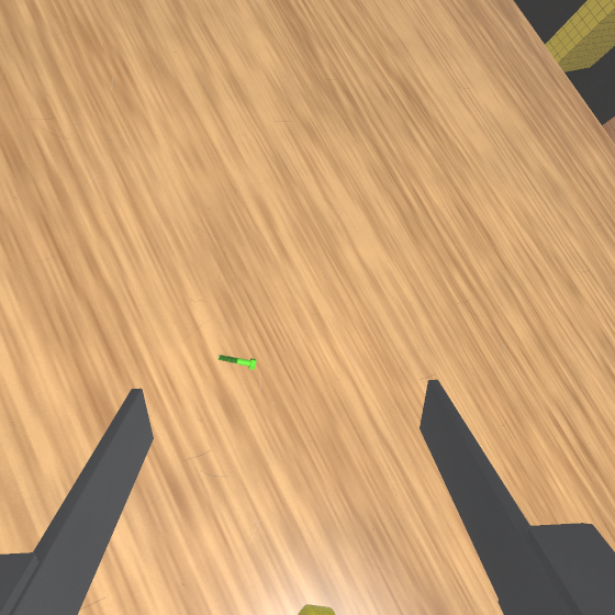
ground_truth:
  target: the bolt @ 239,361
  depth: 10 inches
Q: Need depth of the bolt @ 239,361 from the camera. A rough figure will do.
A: 10 inches.
